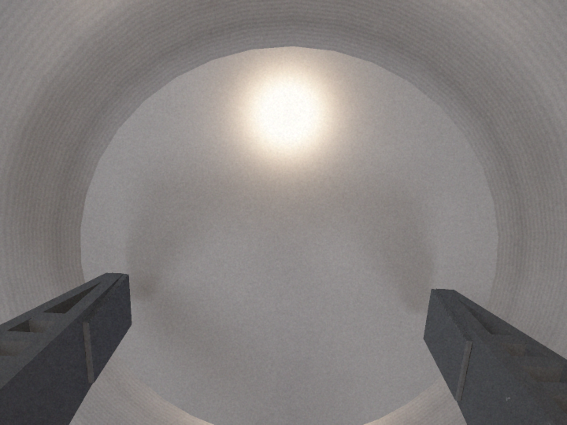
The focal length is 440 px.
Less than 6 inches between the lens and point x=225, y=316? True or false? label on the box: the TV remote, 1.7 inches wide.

True.

